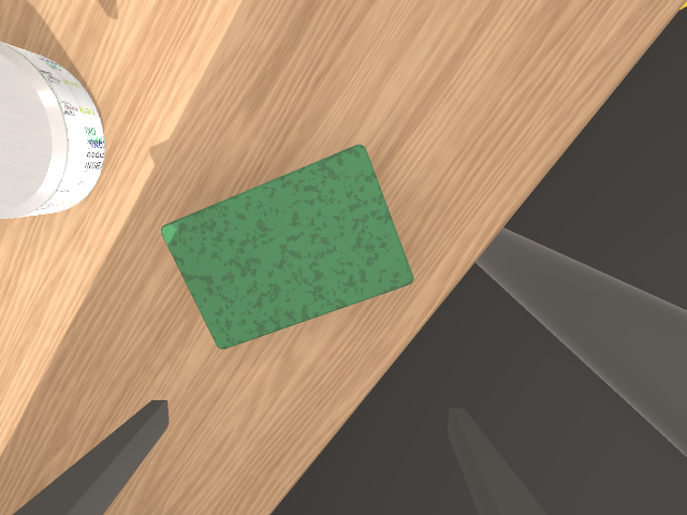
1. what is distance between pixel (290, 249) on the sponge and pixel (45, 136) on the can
12.6 centimetres
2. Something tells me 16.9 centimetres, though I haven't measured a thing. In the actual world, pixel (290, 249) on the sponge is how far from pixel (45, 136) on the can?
12.6 centimetres
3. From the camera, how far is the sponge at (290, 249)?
18.1 centimetres
